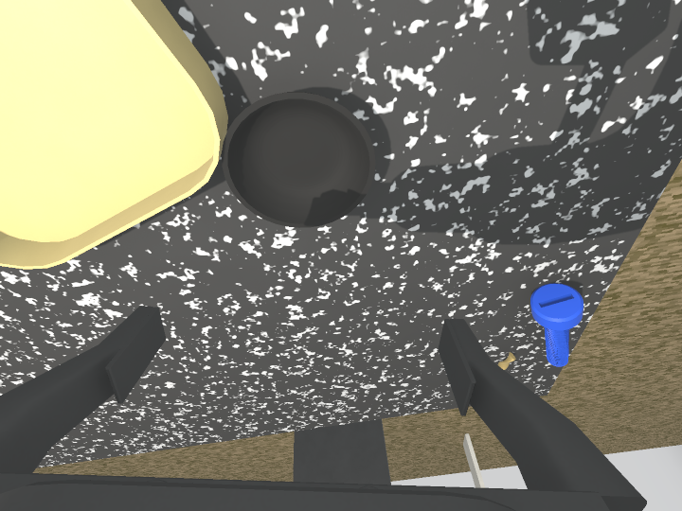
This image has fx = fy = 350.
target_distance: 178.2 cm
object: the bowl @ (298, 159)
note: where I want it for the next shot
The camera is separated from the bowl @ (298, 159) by 19.9 cm.
